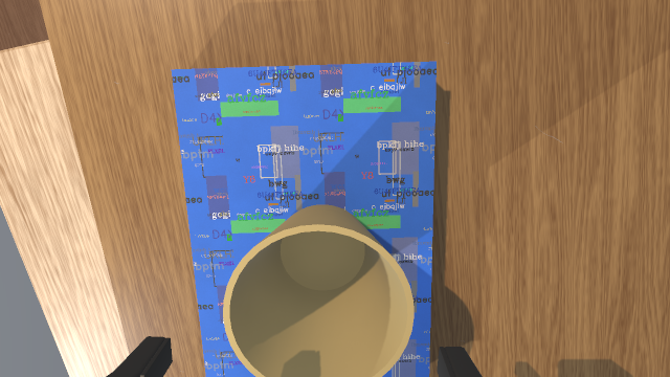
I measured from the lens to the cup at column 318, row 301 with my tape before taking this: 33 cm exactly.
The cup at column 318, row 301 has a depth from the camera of 33 cm.
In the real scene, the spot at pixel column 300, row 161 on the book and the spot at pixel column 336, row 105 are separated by 5 cm, point to point.
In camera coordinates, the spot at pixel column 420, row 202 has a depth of 33 cm.
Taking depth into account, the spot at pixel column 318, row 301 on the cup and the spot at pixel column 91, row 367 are 26 cm apart.
